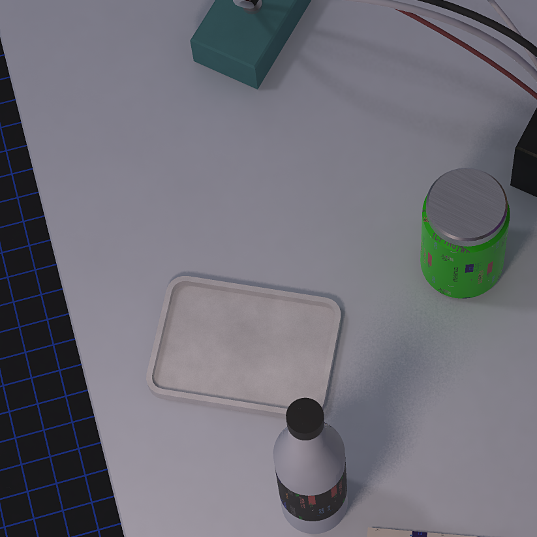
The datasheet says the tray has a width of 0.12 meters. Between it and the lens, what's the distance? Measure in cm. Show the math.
Physical span ≈ 12.0 cm, as given
Edge pixels: (156, 334), (332, 362)
Span in the image = √((332 - 156)² + (362 - 334)²) = 178 px
Focal length ≈ 1930 px
Depth = focal length × physical span / span in the image = 1930 × 12.0 / 178 = 130.1 cm
